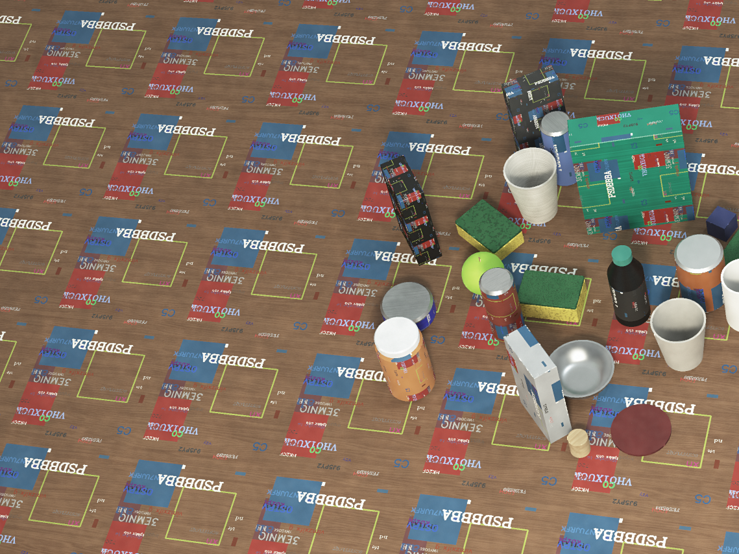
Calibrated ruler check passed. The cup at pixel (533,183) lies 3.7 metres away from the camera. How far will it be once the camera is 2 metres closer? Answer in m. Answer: 1.7 metres.
